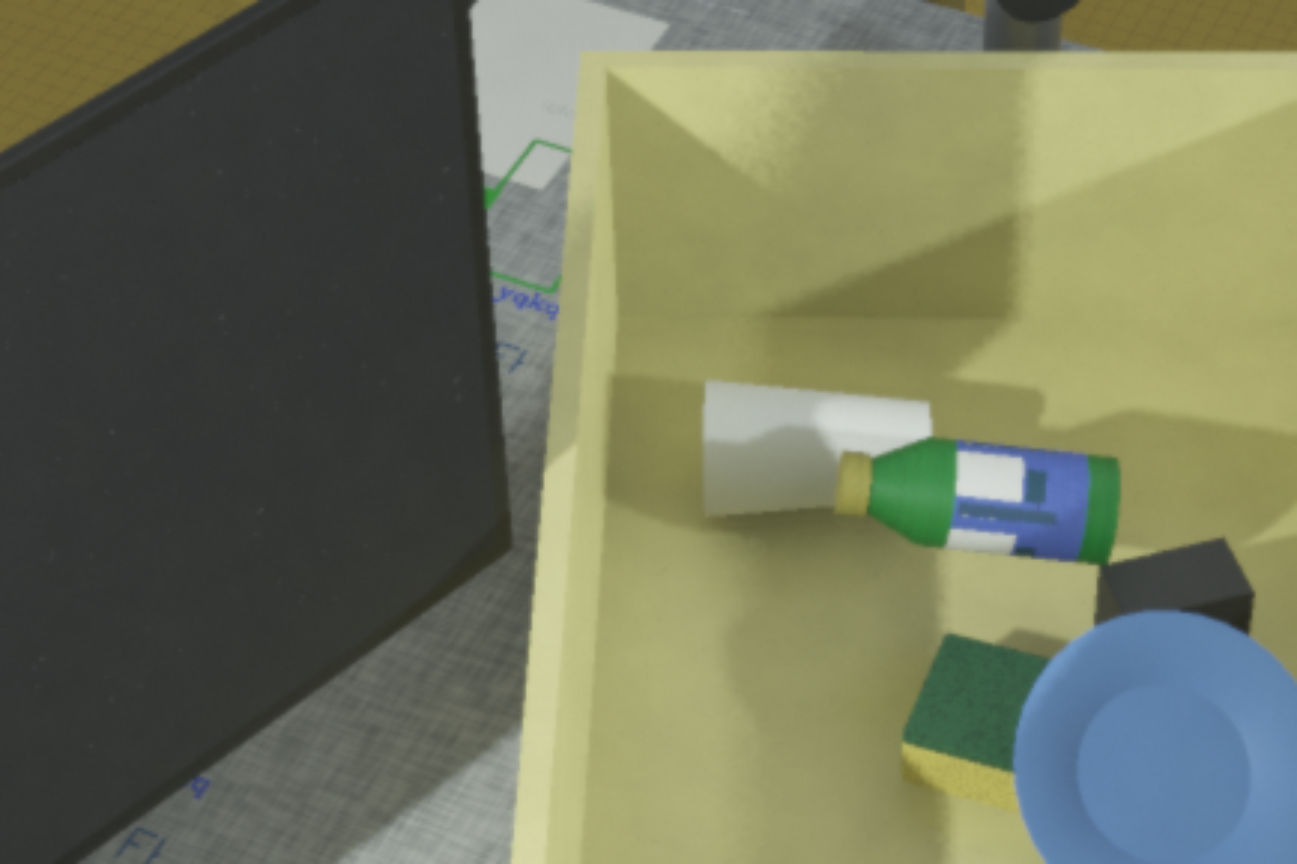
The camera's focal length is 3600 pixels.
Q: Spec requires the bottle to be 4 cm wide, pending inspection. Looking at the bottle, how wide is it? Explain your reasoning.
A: Depth ~ 166.4 cm
Opposite edges: (971, 551), (983, 444)
Apparent size = sqrt((983 - 971)**2 + (551 - 444)**2) = 108 px
True size = depth * apparent size / focal length = 166.4 * 108 / 3600 = 5.0 cm
